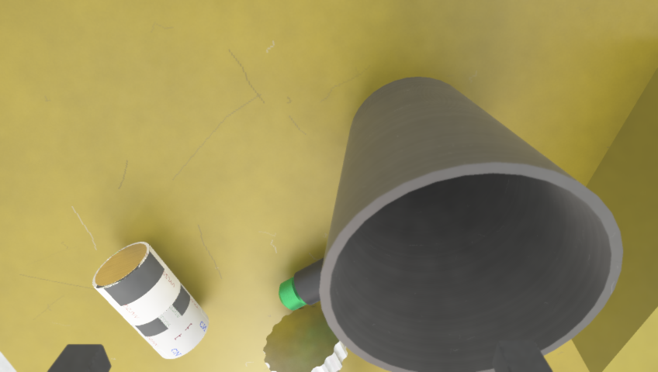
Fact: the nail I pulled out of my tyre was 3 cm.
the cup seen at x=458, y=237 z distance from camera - 19.1 cm
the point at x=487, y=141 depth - 11.9 cm
